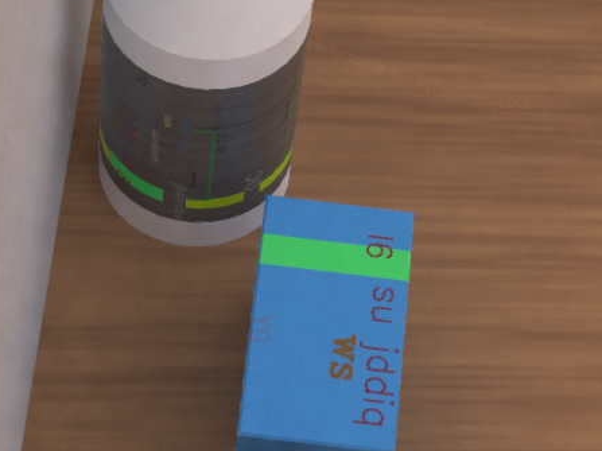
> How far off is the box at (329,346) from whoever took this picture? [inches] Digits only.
30.9
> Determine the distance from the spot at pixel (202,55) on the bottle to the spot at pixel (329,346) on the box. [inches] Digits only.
3.8
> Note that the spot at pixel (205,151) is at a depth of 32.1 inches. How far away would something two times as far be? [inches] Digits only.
64.2
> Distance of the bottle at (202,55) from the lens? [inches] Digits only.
30.5
